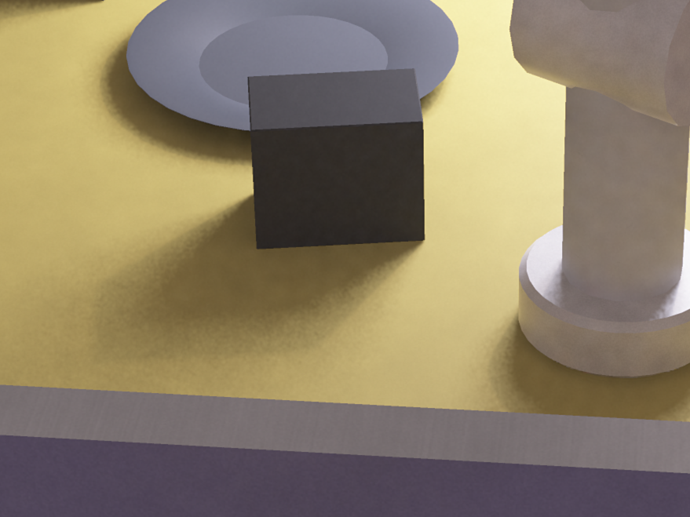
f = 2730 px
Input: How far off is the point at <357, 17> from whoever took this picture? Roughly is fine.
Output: 67 inches, roughly.
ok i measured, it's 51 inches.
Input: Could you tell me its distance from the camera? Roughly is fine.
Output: It's 51 inches away.
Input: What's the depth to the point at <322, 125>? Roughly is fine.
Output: 44 inches.
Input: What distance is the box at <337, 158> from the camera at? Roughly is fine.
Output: The depth is 44 inches.
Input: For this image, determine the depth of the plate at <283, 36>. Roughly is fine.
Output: That's 51 inches.
